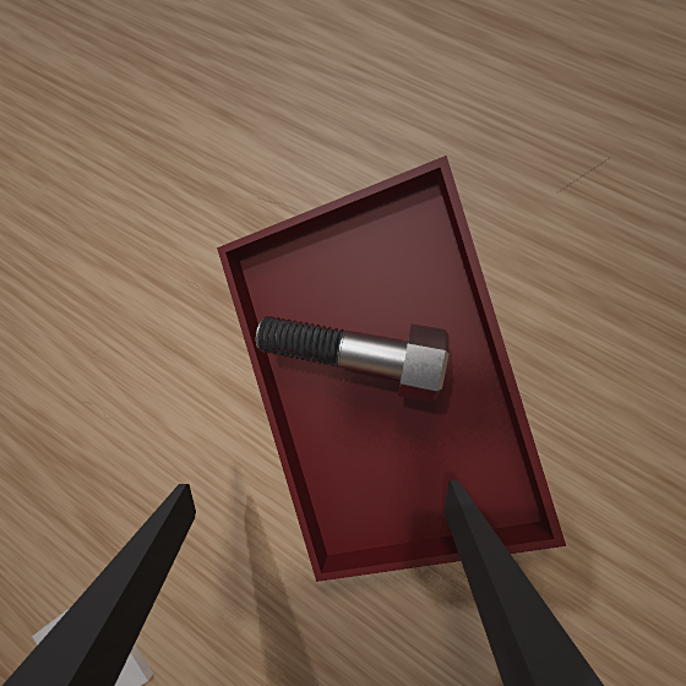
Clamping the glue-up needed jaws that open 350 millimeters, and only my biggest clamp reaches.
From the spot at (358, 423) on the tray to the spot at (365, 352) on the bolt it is 39 millimeters.
